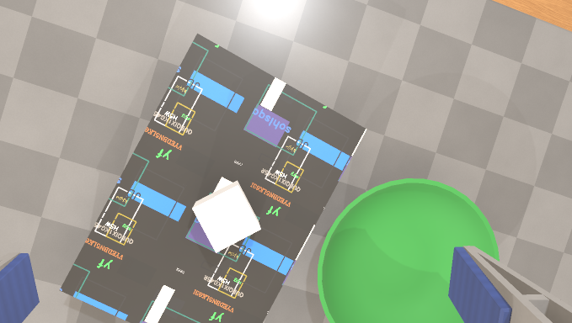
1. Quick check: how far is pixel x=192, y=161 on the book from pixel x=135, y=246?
6.2 cm
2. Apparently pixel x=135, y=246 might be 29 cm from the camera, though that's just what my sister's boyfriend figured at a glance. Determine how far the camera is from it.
26.6 cm
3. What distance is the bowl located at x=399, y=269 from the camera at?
31.9 cm
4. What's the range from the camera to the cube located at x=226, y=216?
24.3 cm
